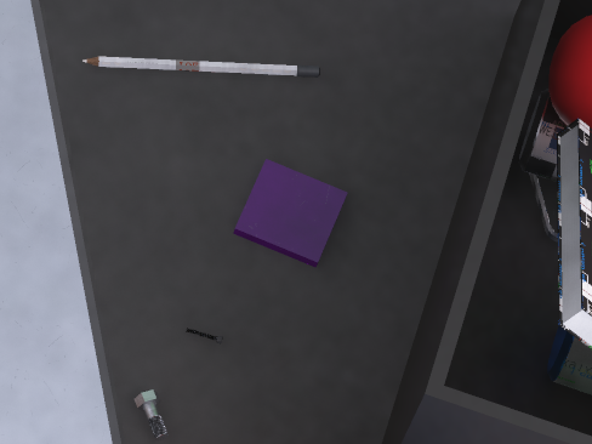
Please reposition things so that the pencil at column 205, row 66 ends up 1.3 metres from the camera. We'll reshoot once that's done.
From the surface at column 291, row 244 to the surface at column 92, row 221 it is 0.12 metres.
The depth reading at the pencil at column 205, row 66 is 1.9 metres.
